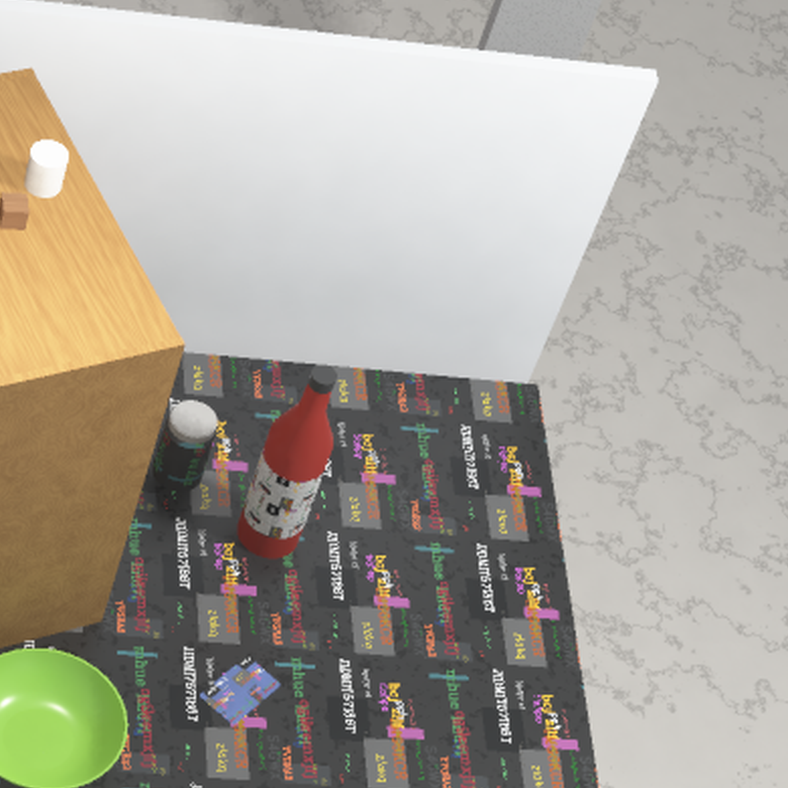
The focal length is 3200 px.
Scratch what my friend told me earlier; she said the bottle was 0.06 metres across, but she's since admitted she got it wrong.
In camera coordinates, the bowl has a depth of 3.61 metres.
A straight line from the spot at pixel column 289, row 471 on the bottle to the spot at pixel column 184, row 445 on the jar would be 0.15 metres long.
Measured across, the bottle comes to 0.07 metres.
